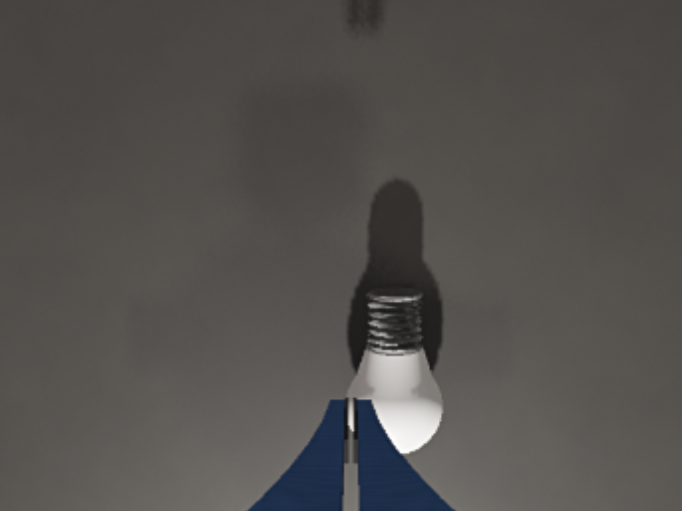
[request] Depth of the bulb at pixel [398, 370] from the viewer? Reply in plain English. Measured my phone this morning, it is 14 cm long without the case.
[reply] Around 18 cm.
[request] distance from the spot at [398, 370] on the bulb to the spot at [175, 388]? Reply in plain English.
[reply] Around 7.9 cm.
